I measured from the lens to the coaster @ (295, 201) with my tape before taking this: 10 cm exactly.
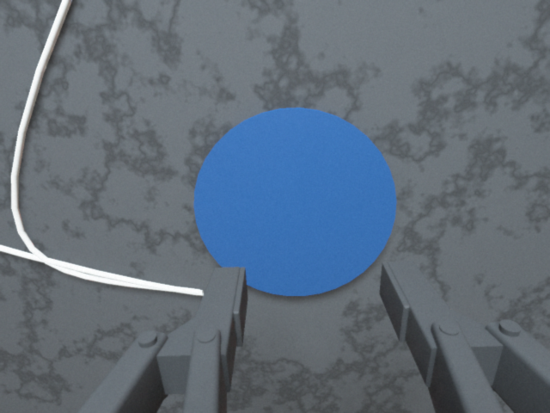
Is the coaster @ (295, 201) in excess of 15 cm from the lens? nope
